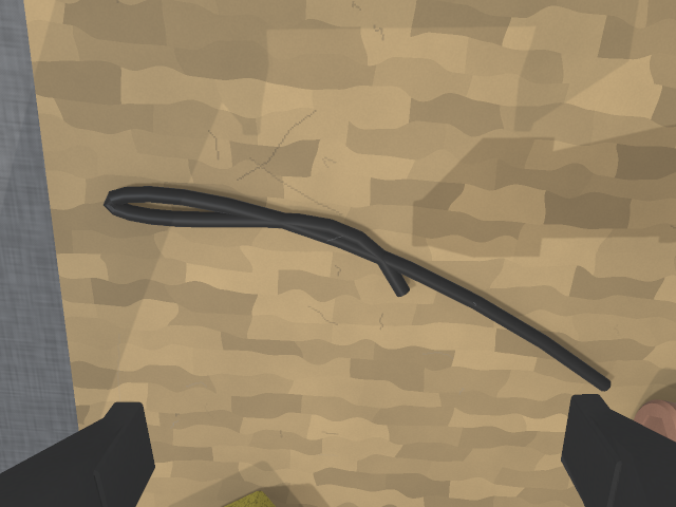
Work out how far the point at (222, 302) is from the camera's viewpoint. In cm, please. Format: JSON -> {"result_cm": 20.8}
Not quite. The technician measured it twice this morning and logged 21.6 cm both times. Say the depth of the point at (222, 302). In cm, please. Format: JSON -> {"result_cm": 21.6}
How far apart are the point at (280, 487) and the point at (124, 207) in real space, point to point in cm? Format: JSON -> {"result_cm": 15.9}
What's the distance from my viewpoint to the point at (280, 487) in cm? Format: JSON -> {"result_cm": 25.1}
